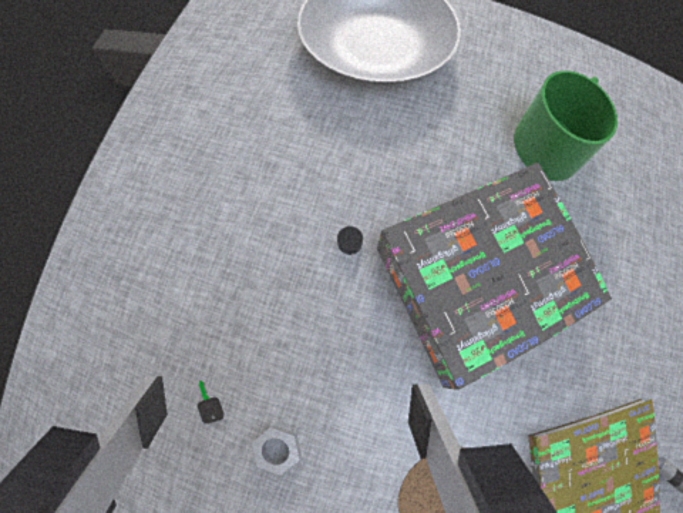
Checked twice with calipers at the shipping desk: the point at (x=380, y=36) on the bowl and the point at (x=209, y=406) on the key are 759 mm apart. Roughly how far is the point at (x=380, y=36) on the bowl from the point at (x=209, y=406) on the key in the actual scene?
759 mm
